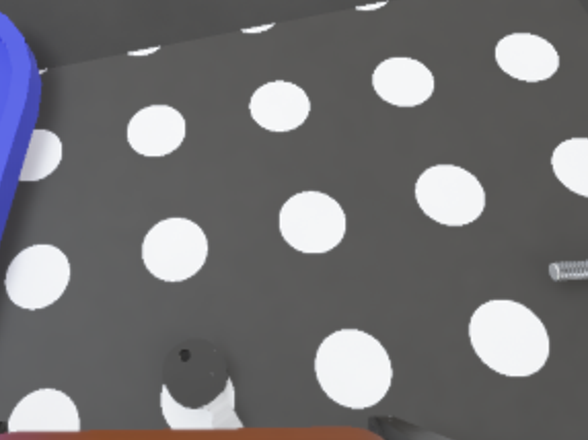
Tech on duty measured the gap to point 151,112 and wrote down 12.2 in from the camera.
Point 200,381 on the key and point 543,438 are 5.4 in apart.
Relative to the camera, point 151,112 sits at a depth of 12.2 in.
